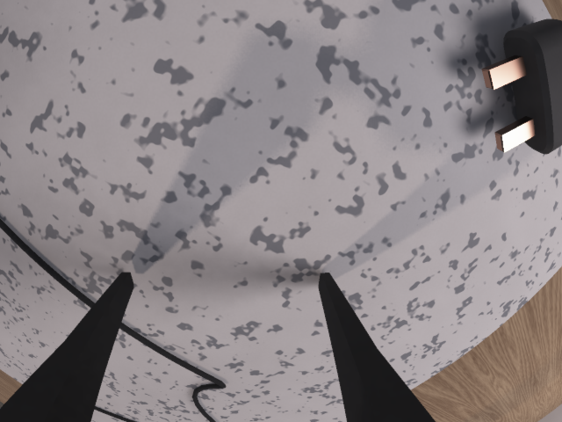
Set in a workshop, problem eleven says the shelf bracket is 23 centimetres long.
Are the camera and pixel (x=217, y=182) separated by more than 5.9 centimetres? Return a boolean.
True
